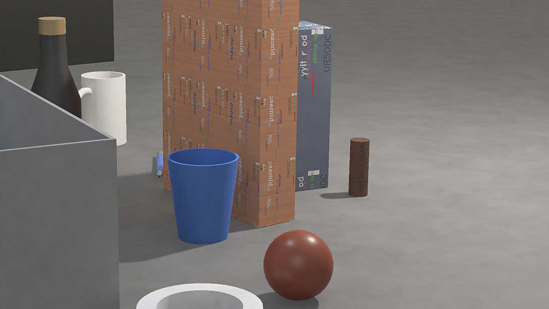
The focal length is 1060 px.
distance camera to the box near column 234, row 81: 121.5 cm
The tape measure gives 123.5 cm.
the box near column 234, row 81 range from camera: 123.5 cm
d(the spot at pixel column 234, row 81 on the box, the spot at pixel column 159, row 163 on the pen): 28.4 cm
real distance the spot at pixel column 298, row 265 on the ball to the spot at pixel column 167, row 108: 43.4 cm
